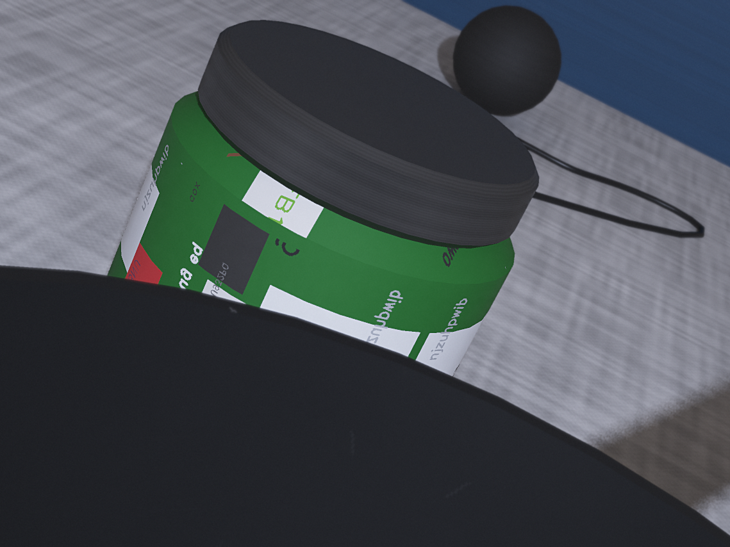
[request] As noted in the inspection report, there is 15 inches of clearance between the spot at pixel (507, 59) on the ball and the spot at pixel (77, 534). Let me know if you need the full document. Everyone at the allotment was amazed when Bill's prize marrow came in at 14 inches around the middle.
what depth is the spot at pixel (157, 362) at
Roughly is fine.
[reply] ~5 inches
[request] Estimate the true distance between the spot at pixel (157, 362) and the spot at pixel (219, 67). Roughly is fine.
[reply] ~3 inches
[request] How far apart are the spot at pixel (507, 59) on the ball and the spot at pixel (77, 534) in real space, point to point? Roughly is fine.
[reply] 15 inches
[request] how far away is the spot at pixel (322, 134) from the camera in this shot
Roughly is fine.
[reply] ~7 inches
